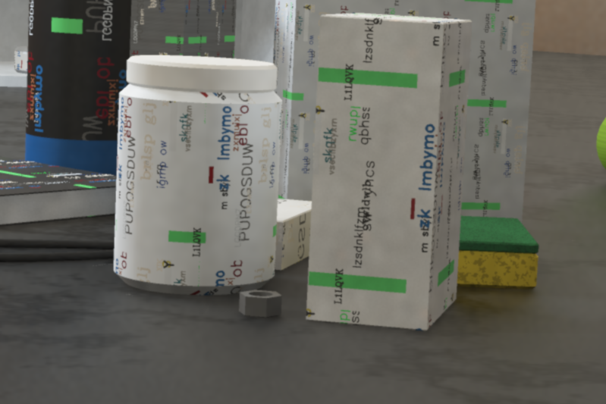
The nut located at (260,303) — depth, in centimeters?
86.7

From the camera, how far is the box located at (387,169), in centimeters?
85.1

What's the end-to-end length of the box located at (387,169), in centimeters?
15.6

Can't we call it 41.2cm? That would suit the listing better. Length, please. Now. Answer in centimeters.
15.6

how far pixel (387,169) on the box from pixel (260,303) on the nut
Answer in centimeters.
9.6

